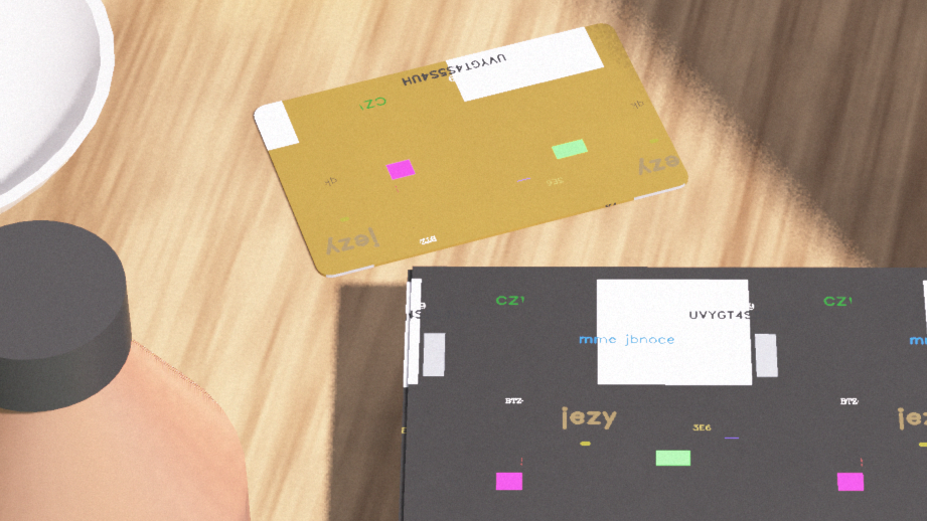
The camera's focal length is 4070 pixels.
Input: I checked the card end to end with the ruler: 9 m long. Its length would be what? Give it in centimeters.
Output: About 9cm, going by the photo. Is 9 m a typo?
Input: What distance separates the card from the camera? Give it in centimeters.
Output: Depth: 91cm.
